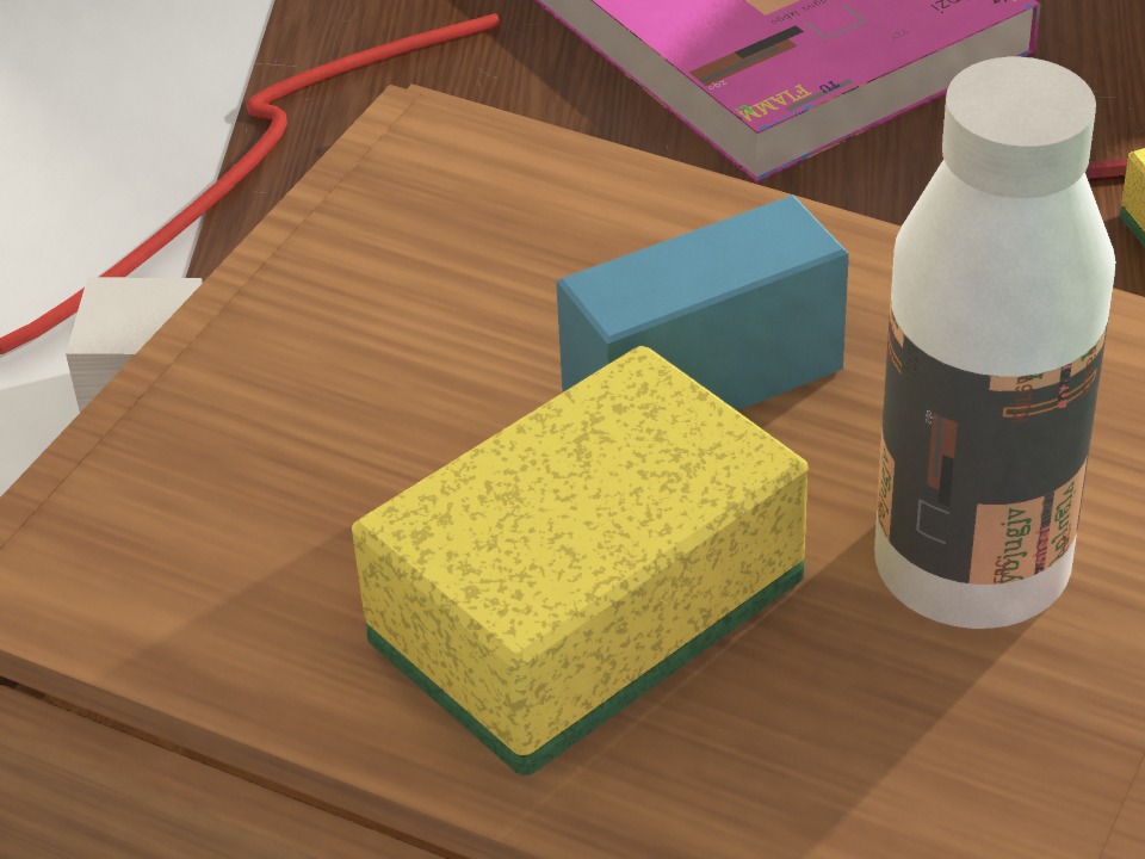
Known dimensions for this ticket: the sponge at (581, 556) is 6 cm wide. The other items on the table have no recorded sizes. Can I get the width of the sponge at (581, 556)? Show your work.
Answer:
Actual span = 6.0 cm, as given
Answer: 6.0 cm
